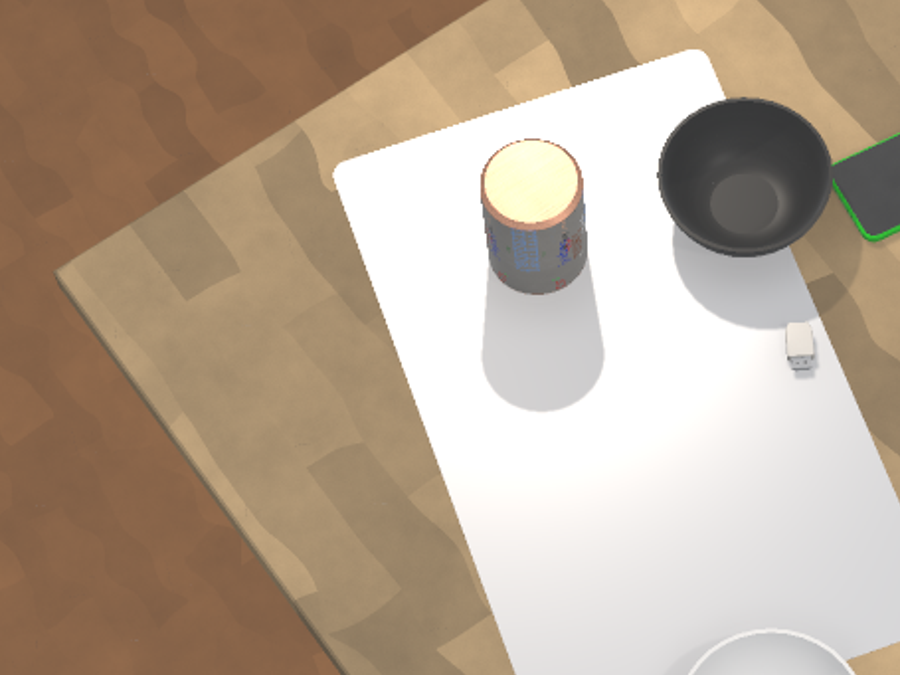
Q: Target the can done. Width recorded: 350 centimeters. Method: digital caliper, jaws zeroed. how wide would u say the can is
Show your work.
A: 350 centimeters can't be right, so I'll go by the picture.
Distance from the camera ≈ 225.1 cm
Opposite edges: (484, 221), (585, 211)
Size in the image = √((585 − 484)² + (221 − 211)²) = 101 px
Focal length ≈ 3180 px
Physical size = distance from the camera × size in the image ÷ focal length = 225.1 × 101 ÷ 3180 = 7.1 cm
